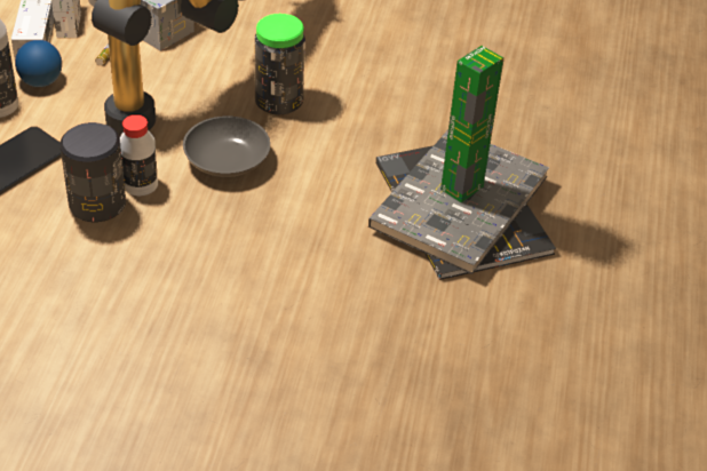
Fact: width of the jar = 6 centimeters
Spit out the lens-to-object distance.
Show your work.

Physical size ≈ 6.0 cm (given)
Edges: (255, 64), (303, 64)
Apparent size = 303 - 255 = 48 px
Focal length ≈ 1270 px
Depth = focal length × physical size / apparent size = 1270 × 6.0 / 48 = 158.8 cm
